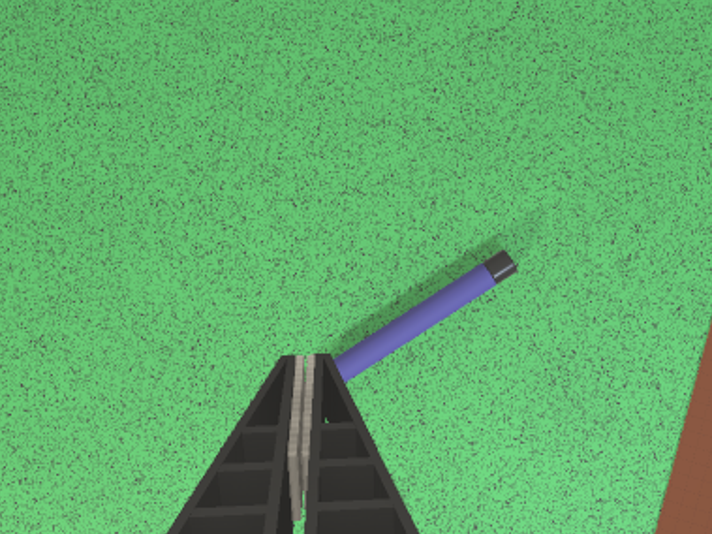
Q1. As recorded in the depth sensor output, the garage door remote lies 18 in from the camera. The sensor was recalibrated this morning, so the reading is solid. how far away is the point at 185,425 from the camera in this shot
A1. It's about 17.8 in away.

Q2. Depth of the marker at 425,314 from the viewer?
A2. 16.6 in.

